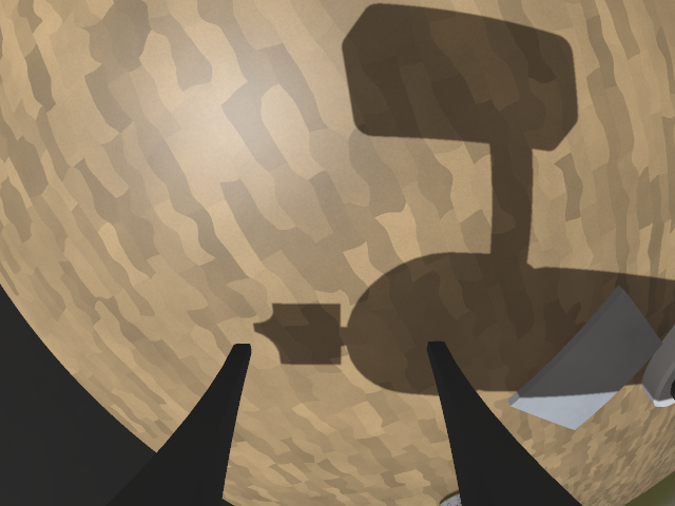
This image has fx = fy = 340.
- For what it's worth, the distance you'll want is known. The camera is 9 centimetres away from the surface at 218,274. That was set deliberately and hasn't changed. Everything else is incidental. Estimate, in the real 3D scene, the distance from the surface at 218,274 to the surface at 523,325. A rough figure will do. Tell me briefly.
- Straight line: 10 centimetres.
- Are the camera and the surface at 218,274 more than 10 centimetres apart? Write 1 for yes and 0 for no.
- 0
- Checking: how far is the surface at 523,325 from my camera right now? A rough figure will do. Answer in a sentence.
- It's 10 centimetres away.
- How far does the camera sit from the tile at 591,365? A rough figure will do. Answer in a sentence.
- The depth is 10 centimetres.
